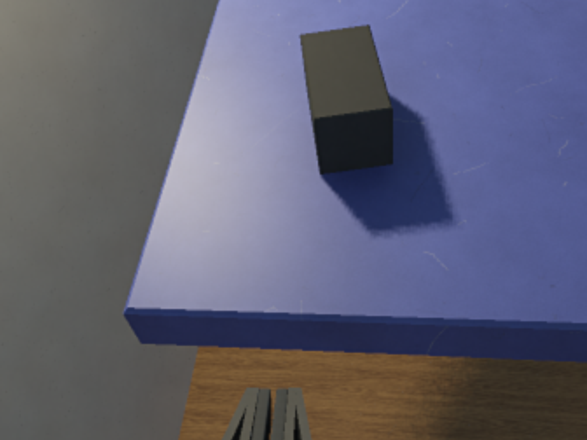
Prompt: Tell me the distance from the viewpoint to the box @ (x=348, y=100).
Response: 278 mm

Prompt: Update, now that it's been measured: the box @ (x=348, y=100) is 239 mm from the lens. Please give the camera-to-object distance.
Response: 239 mm

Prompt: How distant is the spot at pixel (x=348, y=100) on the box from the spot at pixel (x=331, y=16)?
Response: 101 mm

